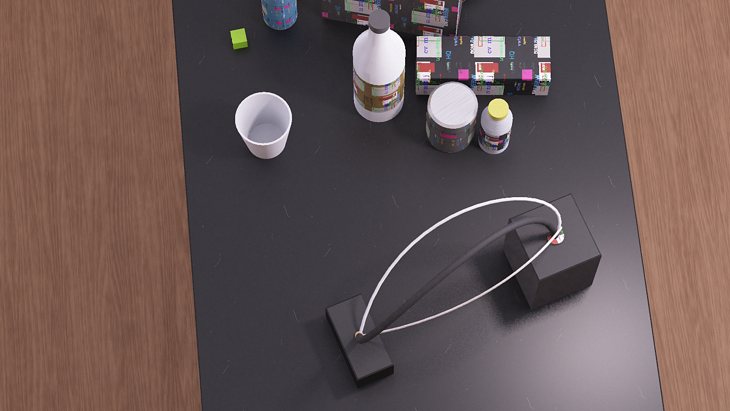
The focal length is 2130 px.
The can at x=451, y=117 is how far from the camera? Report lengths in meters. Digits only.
3.12
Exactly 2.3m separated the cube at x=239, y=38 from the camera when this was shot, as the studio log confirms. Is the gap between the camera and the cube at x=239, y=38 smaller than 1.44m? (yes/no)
no
